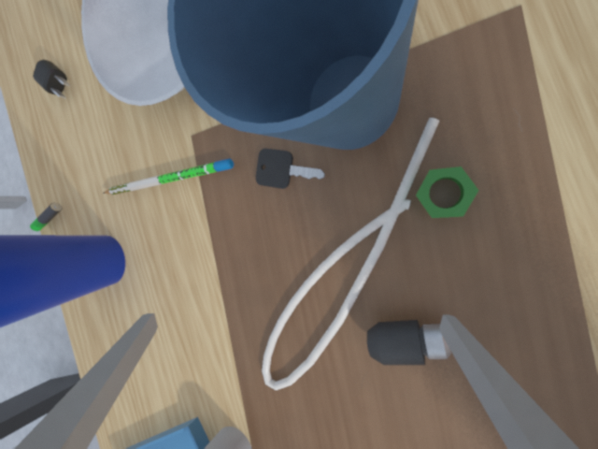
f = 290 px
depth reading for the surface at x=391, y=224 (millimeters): 172
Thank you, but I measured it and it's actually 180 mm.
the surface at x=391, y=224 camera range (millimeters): 180
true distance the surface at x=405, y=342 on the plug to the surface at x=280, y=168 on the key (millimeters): 136
